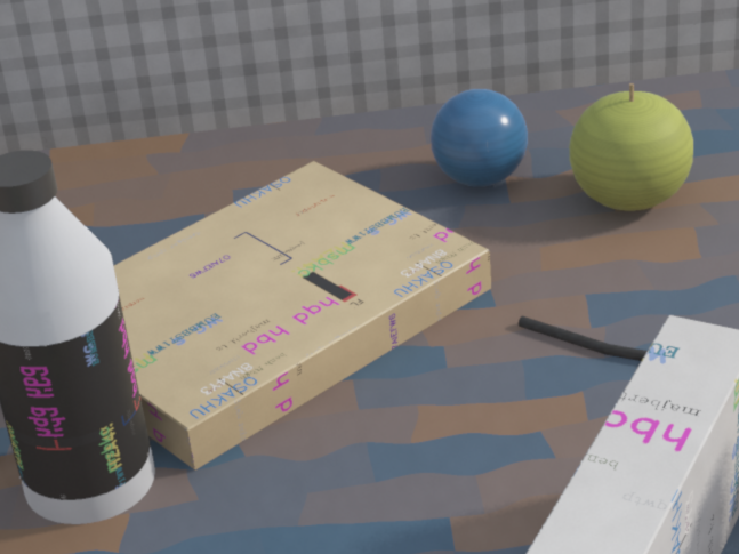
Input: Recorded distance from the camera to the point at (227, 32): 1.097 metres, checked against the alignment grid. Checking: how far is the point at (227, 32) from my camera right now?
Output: 1.097 metres
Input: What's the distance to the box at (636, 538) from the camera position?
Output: approximately 0.622 metres
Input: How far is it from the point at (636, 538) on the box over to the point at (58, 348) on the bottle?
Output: approximately 0.265 metres
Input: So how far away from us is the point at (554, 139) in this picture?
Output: approximately 1.042 metres
